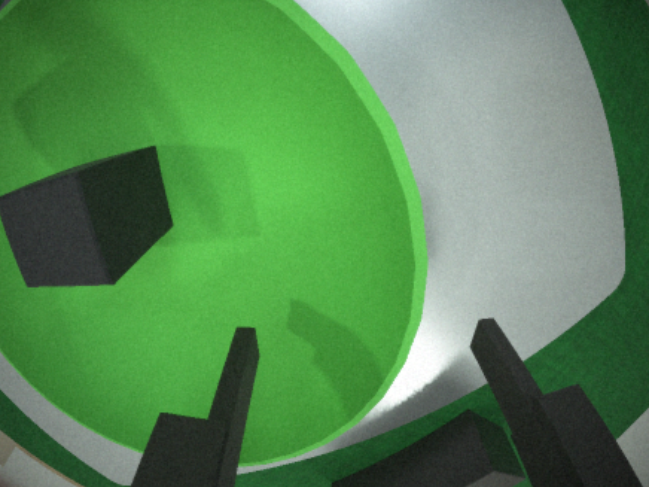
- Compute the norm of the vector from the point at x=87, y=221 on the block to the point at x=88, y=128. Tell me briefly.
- Looks like 2.3 in.
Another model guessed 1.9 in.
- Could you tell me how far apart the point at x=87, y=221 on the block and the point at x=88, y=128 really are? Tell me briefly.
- Straight line: 2.3 in.
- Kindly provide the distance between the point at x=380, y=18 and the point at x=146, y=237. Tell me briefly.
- That's roughly 4.1 in.
